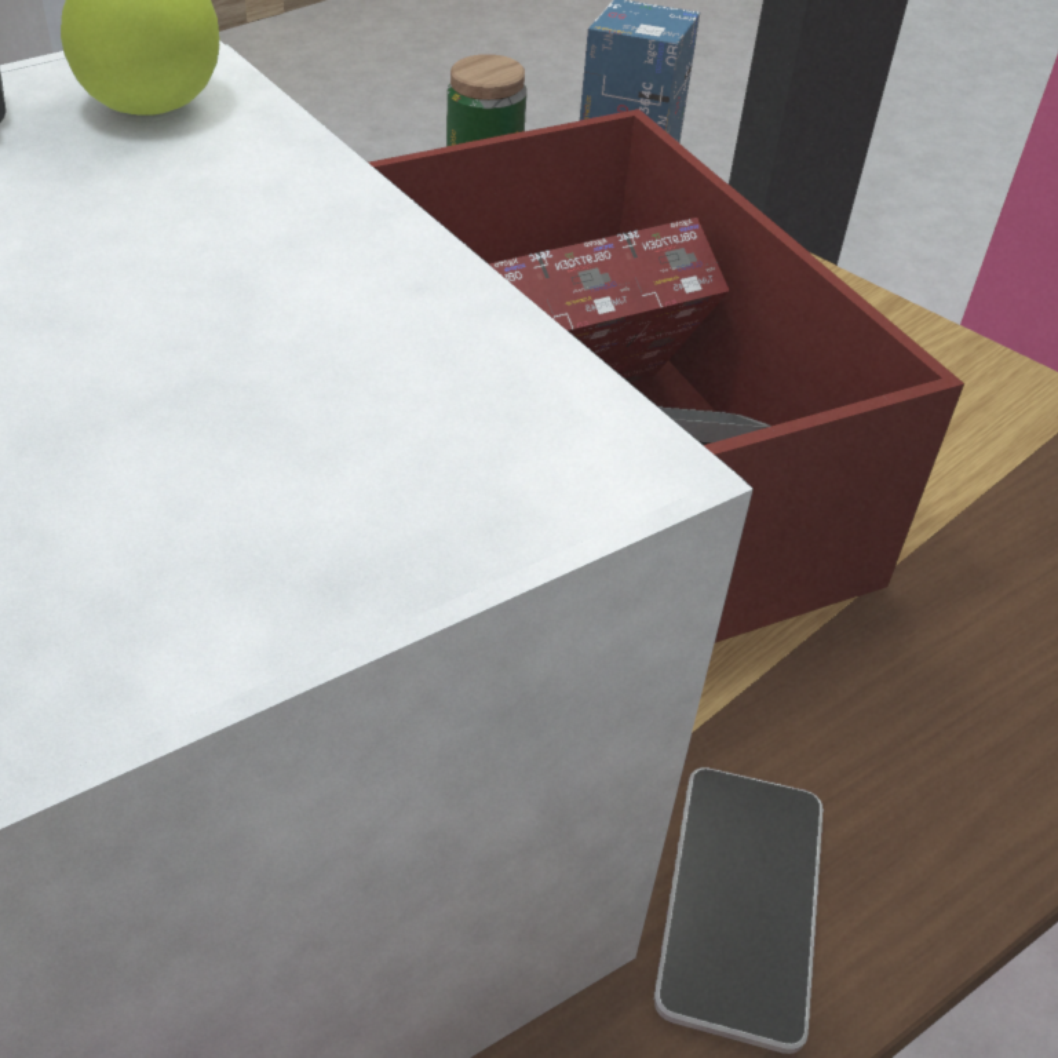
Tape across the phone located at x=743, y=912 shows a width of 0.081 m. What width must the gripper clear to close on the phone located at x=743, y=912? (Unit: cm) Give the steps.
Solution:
True size = 8.1 cm (from the question)
Answer: 8.1 cm
